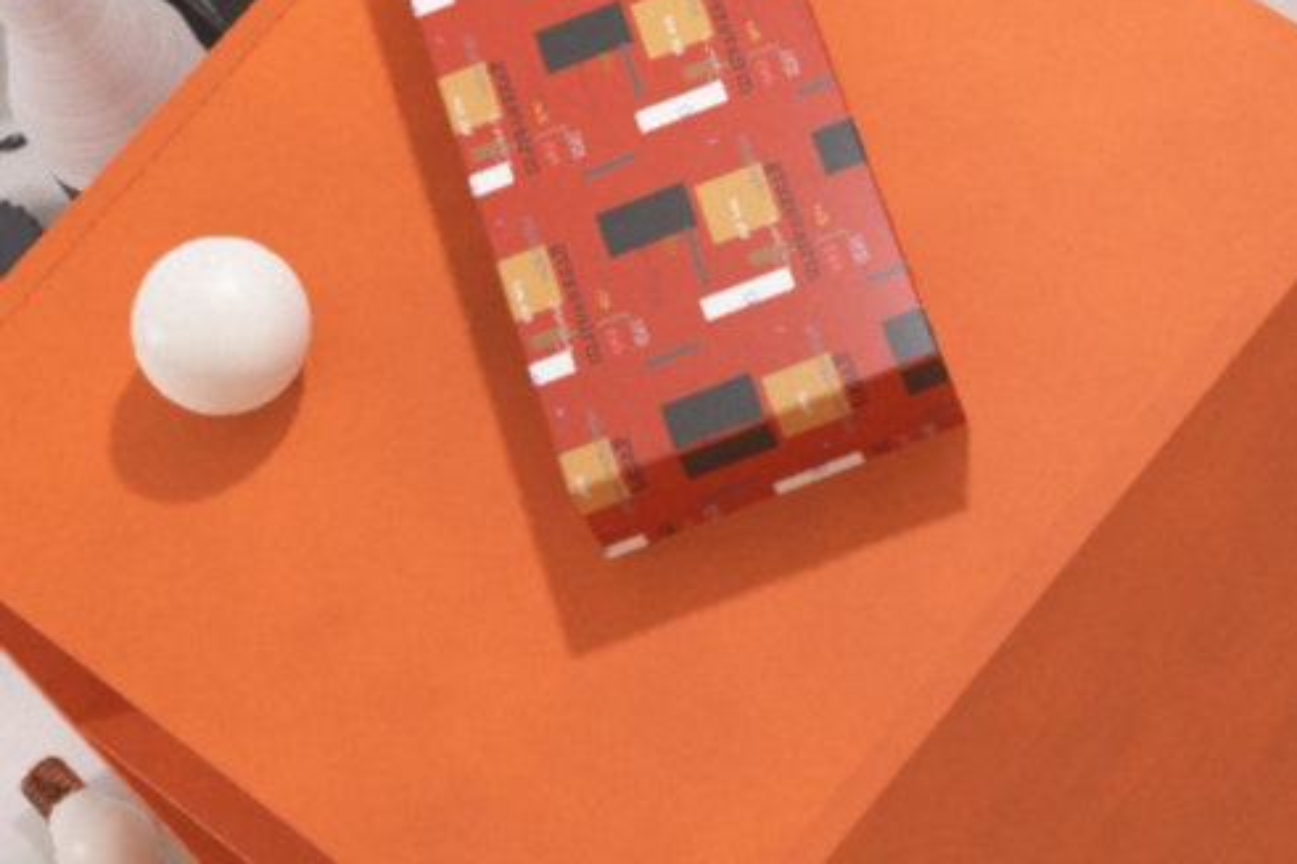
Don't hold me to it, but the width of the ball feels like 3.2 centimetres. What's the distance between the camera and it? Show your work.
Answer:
Actual size ≈ 4.2 cm
Edge pixels: (133, 326), (310, 326)
Size in pixels = 310 − 133 = 177 px
Focal length ≈ 4580 px
Distance from the camera = focal length × actual size ÷ size in pixels = 4580 × 4.2 ÷ 177 = 108.7 cm
